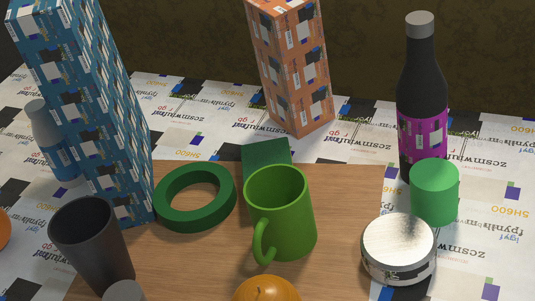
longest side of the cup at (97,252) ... 0.108 m
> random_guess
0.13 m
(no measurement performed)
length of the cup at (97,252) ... 0.108 m
